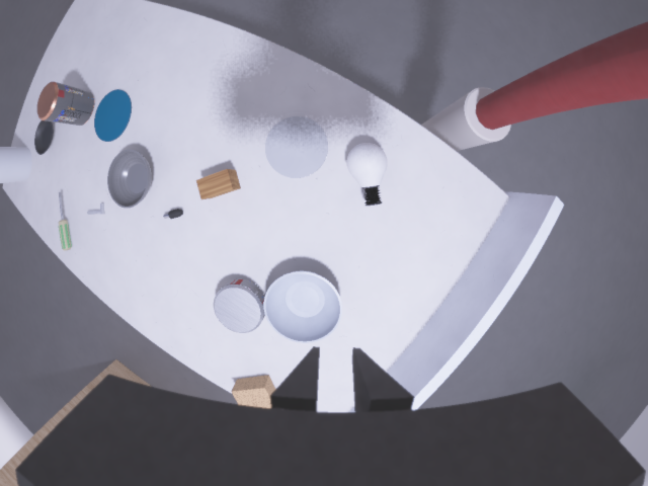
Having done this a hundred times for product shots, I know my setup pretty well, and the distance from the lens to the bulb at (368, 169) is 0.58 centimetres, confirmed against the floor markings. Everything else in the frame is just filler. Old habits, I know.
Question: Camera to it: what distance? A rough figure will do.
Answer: It looks closer to 36 centimetres, so I'd double-check that 0.58 centimetres.

